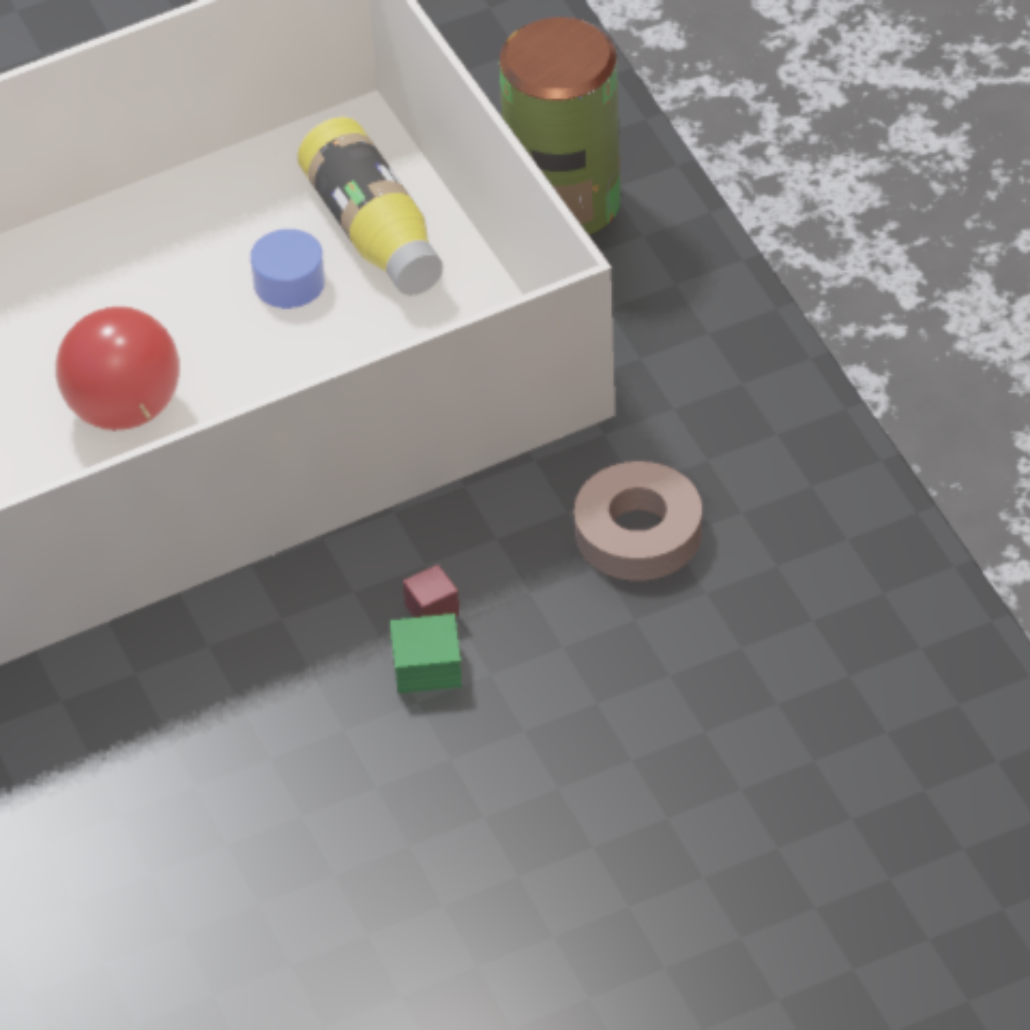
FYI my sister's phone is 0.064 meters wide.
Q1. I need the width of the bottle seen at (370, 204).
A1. 0.04 meters.

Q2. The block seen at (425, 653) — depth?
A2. 2.67 meters.

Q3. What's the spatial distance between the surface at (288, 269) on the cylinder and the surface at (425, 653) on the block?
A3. 0.29 meters.

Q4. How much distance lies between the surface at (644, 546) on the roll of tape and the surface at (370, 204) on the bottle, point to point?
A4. 0.28 meters.

